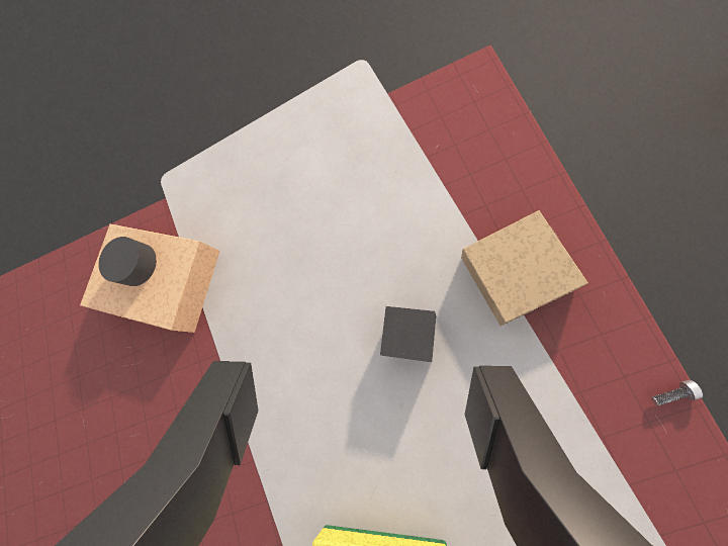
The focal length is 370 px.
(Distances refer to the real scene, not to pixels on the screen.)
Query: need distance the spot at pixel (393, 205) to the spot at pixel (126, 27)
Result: 233.1 centimeters
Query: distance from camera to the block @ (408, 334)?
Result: 32.3 centimeters
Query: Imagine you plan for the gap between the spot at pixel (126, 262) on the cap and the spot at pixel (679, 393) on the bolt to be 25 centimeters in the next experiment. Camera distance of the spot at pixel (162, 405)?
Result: 40.6 centimeters
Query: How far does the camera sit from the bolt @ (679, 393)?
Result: 30.1 centimeters
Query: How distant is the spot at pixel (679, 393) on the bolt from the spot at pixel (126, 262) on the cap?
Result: 51.7 centimeters
